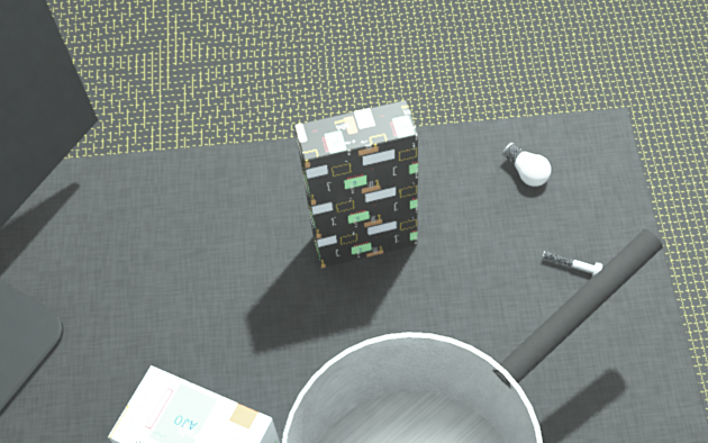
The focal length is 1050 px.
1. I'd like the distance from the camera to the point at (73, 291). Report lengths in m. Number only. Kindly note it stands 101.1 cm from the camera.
1.011
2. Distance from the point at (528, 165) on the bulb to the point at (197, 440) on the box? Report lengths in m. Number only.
0.415
